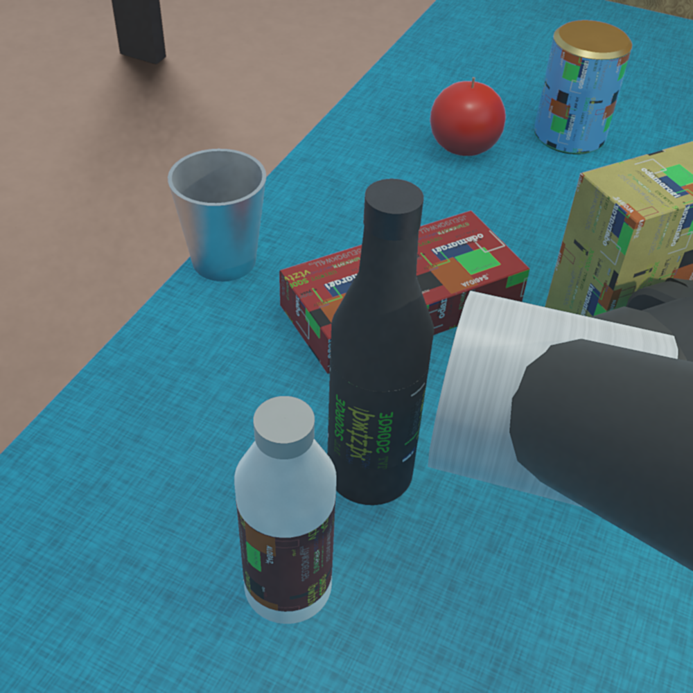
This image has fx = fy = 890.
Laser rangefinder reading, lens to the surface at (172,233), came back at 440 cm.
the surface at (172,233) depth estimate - 440 cm
